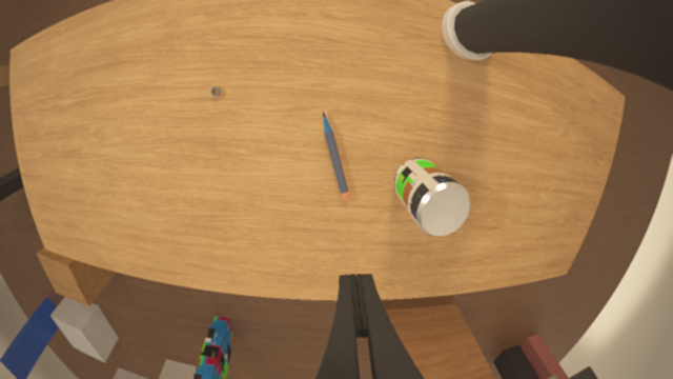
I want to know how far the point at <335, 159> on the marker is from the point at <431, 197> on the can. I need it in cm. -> 14.2
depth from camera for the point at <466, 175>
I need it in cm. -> 40.2
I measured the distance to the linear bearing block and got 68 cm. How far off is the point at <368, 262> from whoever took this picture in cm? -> 45.3
